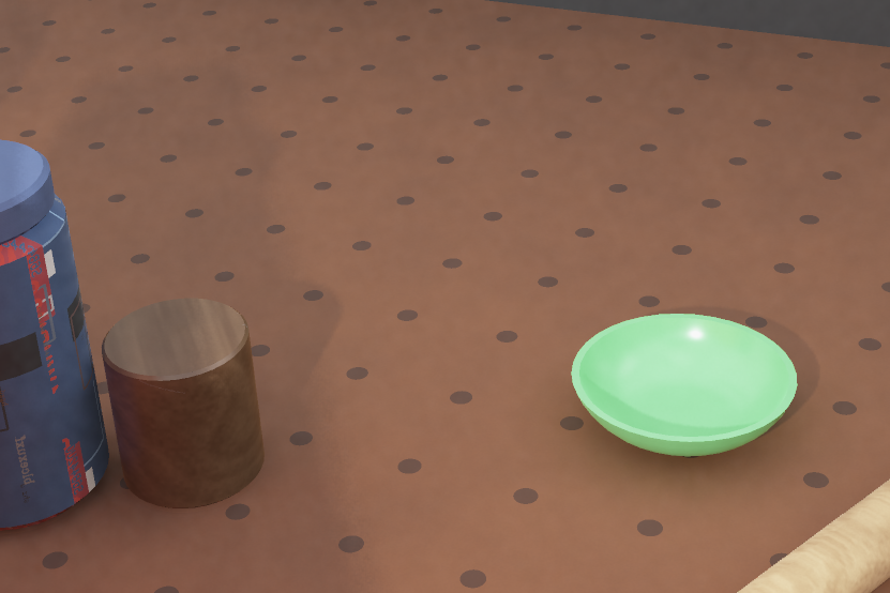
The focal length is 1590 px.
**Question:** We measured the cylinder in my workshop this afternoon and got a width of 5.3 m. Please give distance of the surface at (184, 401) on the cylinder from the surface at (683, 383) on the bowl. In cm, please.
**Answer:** 20.3 centimeters.

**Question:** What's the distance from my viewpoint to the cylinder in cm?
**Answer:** 57.1 centimeters.

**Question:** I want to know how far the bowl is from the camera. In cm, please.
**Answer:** 63.7 centimeters.

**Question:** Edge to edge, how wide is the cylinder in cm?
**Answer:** 5.3 m can't be right. It looks like about 5.3 centimeters.

